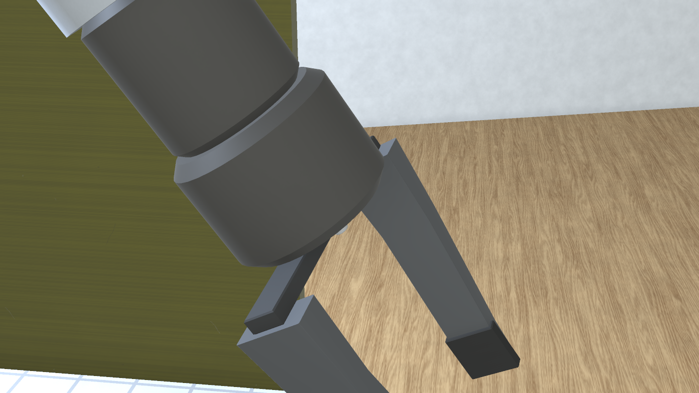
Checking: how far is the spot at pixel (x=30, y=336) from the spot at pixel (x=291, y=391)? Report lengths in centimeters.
55.3cm
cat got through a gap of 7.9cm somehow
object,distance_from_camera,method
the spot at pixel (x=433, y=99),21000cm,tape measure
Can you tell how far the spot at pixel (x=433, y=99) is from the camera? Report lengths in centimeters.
21000cm can't be right. It looks like about 370.4cm.
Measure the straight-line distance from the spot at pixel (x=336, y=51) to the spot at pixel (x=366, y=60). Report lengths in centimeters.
13.9cm
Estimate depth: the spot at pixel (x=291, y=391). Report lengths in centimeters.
27.3cm
